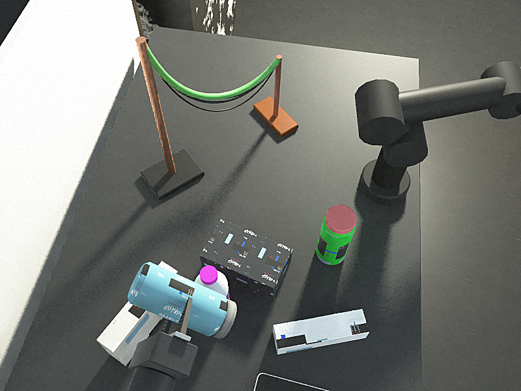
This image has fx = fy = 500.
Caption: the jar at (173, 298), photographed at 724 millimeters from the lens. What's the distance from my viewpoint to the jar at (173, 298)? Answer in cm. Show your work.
Depth = 72.4 cm (from the question)
There's nothing to calculate: the depth is 72.4 cm.
